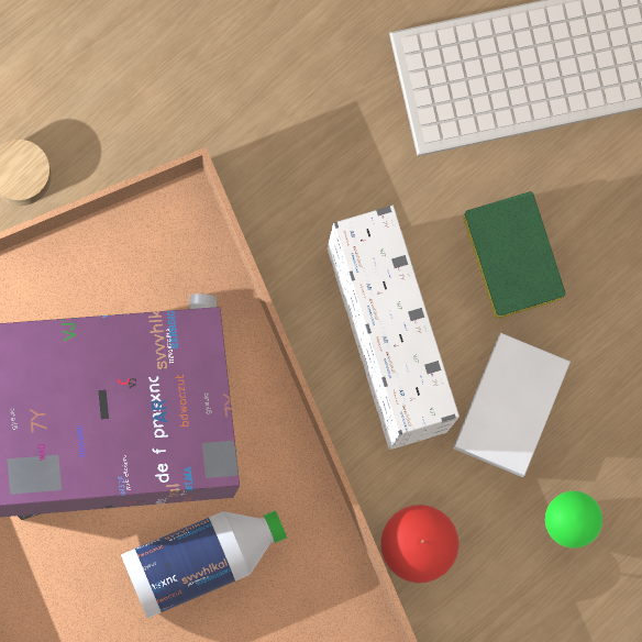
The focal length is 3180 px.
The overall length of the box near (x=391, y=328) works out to 0.23 metres.
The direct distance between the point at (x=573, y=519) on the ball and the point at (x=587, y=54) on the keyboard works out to 0.48 metres.
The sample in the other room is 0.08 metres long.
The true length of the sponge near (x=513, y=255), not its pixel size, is 0.11 metres.
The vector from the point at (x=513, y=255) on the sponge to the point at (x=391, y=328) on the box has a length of 0.21 metres.
